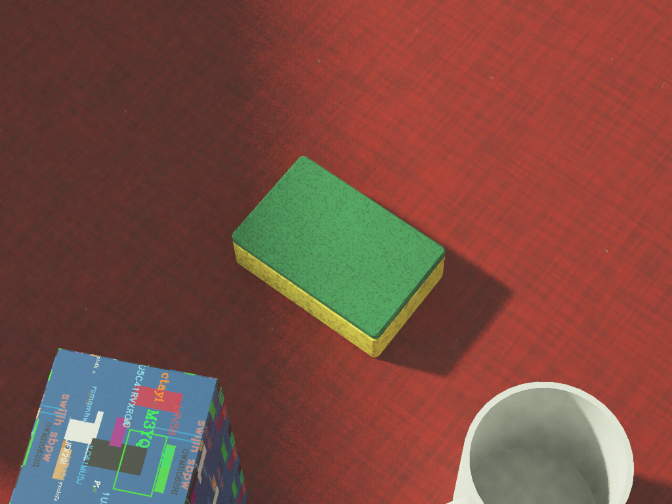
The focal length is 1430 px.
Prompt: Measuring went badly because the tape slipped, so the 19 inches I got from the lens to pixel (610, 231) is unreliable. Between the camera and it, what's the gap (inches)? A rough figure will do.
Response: 32 inches

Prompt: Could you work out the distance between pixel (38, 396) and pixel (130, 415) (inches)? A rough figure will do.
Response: 8 inches

